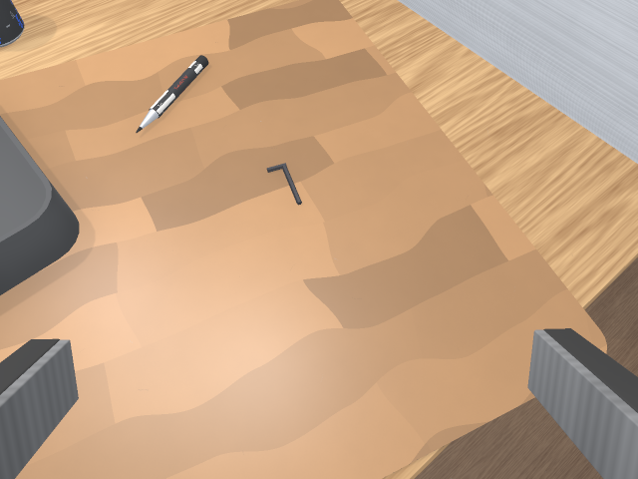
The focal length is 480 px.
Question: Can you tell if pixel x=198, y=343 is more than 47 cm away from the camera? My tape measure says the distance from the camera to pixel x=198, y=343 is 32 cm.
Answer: No

